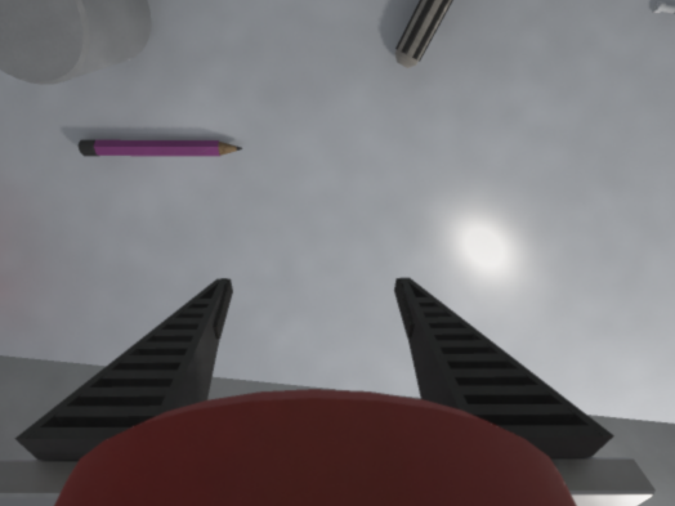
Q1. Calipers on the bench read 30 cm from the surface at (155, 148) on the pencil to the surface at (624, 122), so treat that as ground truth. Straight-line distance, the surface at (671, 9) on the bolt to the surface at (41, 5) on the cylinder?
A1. 29.7 cm

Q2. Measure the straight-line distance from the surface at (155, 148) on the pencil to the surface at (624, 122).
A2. 30 cm

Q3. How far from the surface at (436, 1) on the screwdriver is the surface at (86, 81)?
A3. It comes to 19.5 cm.

